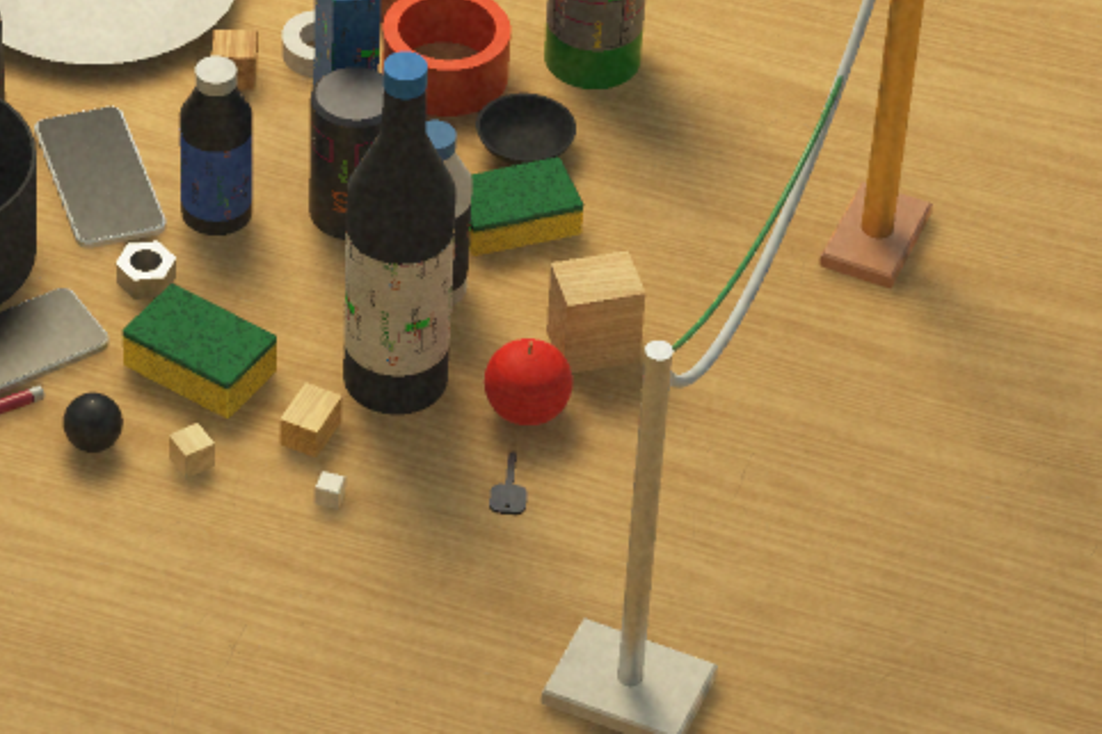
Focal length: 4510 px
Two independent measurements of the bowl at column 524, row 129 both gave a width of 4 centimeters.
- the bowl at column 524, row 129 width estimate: 4 centimeters.
